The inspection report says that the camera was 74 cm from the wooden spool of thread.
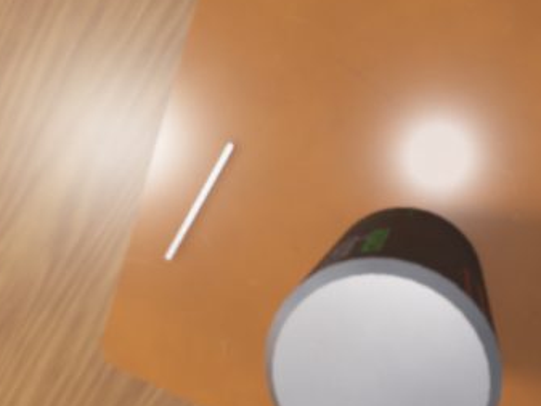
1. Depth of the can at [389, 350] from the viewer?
Depth: 17 cm.
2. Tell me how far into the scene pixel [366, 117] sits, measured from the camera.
About 27.1 cm.
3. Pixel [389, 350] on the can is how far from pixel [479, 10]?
About 16 cm apart.
